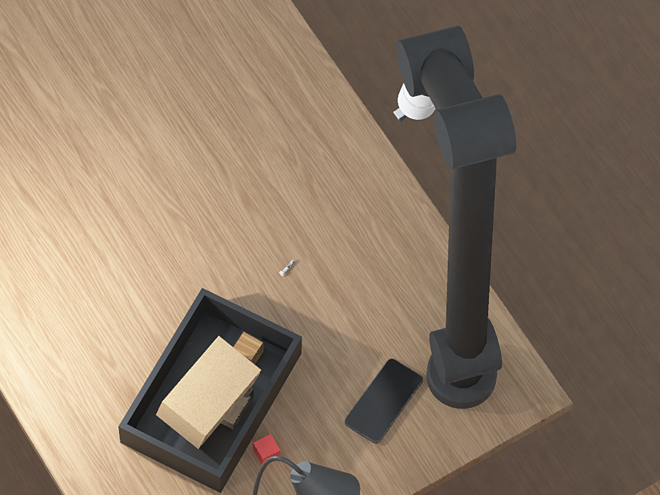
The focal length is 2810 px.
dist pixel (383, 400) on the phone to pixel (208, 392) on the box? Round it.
0.3 m

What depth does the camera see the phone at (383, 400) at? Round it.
4.9 m

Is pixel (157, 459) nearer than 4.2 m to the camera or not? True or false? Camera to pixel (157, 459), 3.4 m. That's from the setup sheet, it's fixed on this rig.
True

